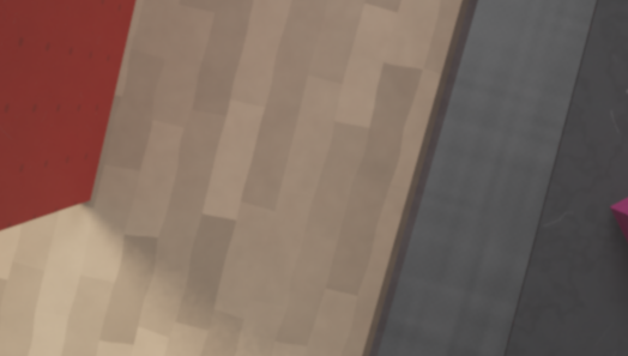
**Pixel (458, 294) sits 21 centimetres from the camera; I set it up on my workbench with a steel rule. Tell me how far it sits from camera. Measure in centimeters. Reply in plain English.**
It's 21 cm away.

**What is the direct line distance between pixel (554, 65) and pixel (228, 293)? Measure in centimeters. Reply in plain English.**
It comes to 74.3 cm.

